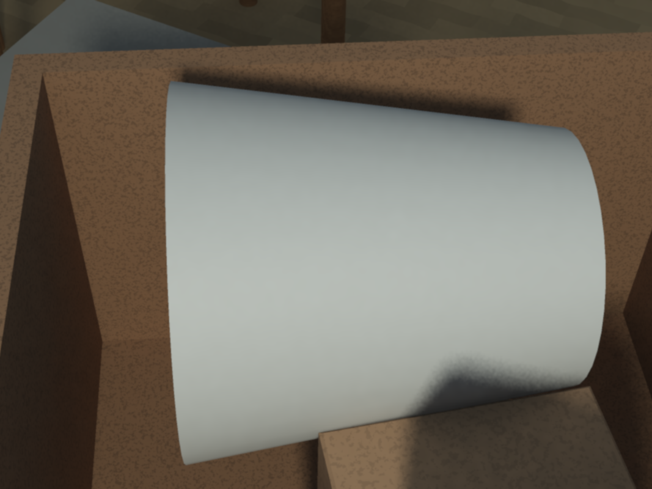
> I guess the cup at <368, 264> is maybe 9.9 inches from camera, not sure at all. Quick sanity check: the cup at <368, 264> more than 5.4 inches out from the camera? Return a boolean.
true
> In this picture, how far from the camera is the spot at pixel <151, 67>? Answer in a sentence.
I'd say 11.4 inches.
